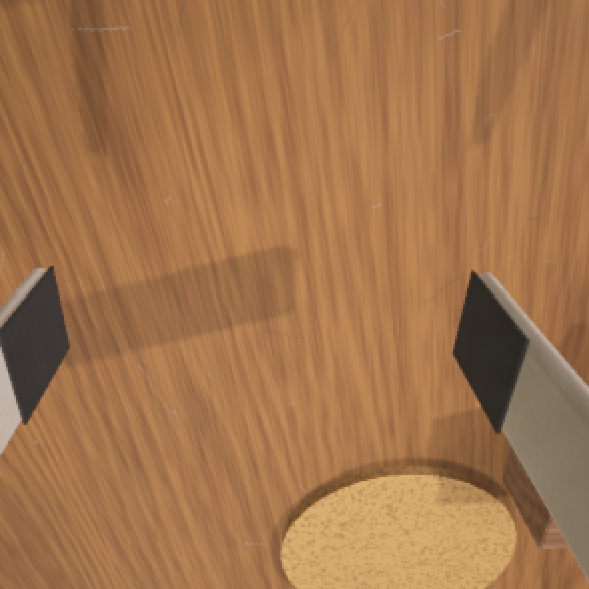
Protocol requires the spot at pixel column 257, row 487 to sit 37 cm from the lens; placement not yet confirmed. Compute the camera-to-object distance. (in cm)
20

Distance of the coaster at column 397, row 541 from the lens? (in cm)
21

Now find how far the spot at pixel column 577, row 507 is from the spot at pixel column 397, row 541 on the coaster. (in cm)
15

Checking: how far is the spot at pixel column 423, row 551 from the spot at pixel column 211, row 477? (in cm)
10

